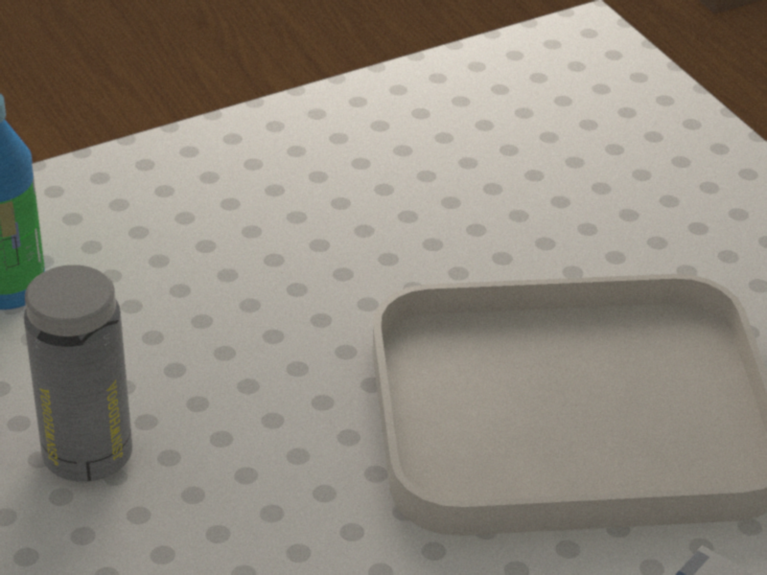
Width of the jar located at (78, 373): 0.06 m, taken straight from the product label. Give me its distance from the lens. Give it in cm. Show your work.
Actual size = 6.0 cm (as stated)
Edges: (32, 377), (125, 368)
Size in the image = sqrt((125 - 32)**2 + (377 - 368)**2) = 93 px
Focal length ~ 1920 px
Distance from the camera = focal length * actual size / size in the image = 1920 * 6.0 / 93 = 123.9 cm
